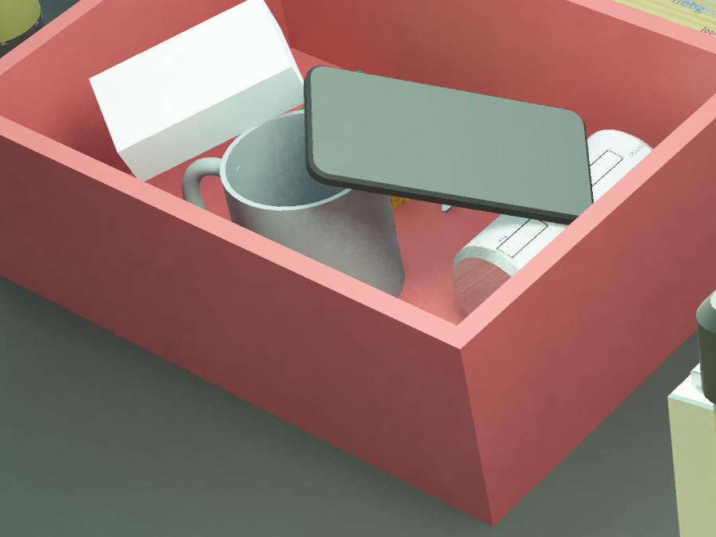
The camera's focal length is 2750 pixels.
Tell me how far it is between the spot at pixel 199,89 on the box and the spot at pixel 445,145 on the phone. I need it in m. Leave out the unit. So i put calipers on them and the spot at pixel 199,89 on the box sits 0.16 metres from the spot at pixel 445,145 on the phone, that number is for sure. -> 0.16
